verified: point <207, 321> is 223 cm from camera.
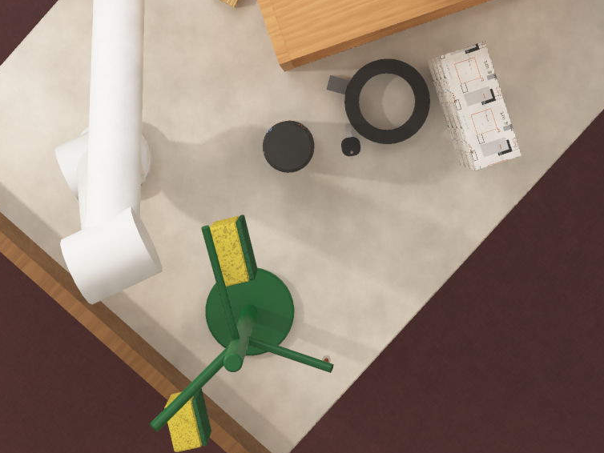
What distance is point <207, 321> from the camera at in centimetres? I'll go with the given 223 cm.
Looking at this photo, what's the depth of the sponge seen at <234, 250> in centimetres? The depth is 188 cm.
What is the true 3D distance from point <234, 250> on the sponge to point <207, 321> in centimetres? Straight line: 36 cm.
